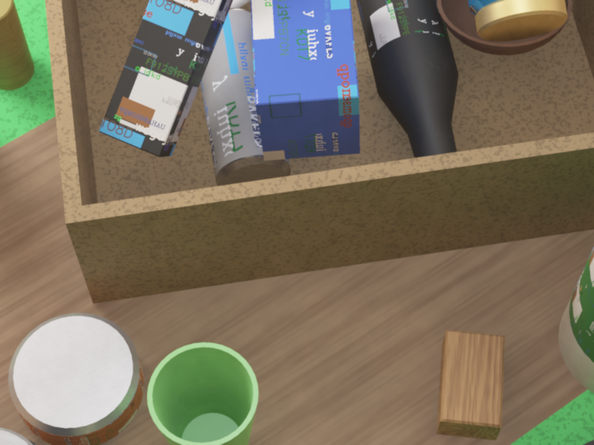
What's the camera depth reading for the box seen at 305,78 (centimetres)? 82.6 centimetres.
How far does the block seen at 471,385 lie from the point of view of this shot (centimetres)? 83.9 centimetres.
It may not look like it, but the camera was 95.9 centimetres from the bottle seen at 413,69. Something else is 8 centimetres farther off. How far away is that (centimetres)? 103.9 centimetres.
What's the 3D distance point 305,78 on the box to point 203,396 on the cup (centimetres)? 22.5 centimetres.
